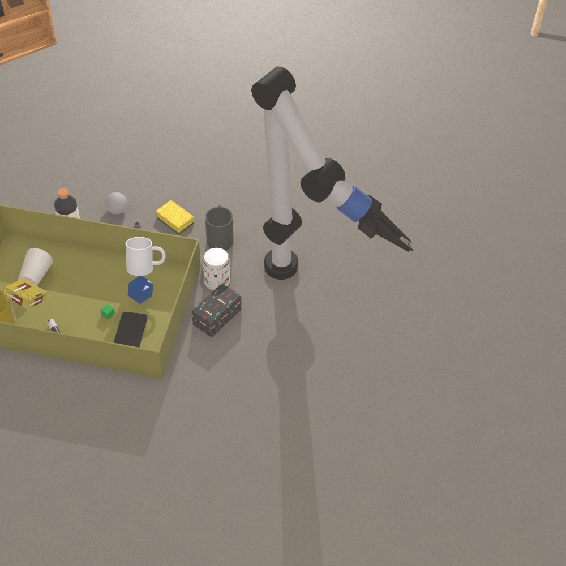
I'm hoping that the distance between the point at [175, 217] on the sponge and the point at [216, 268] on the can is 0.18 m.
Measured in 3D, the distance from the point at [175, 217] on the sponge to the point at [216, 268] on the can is 0.3 m.
